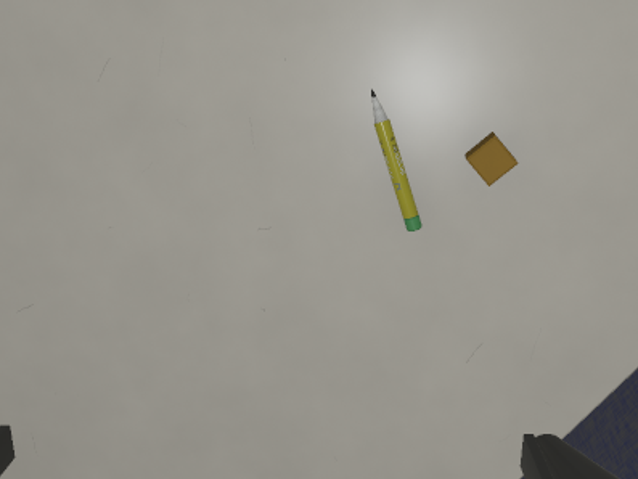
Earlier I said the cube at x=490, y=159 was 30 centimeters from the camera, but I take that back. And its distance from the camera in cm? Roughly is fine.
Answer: 37
